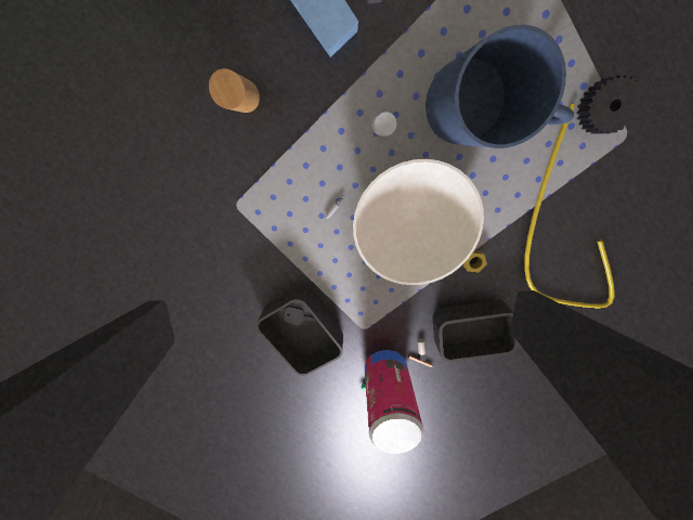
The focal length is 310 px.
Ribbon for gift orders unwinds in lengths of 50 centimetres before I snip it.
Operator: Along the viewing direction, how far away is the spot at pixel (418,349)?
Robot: Depth: 46 centimetres.
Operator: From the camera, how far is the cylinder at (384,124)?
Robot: That's 32 centimetres.
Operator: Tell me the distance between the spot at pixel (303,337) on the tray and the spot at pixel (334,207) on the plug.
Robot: I get 20 centimetres.
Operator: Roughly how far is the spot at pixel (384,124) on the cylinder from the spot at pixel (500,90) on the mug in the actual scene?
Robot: Looks like 13 centimetres.
